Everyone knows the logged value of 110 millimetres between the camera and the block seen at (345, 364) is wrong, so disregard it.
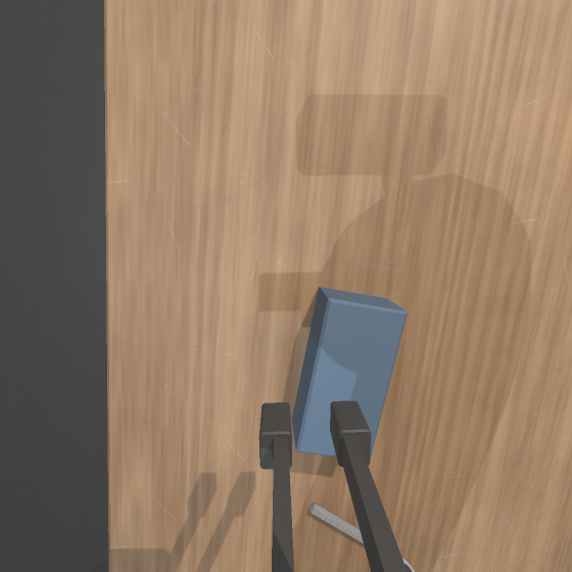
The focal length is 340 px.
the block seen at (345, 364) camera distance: 167 millimetres
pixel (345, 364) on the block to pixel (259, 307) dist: 58 millimetres
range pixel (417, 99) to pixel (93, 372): 1083 millimetres
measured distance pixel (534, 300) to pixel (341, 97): 164 millimetres
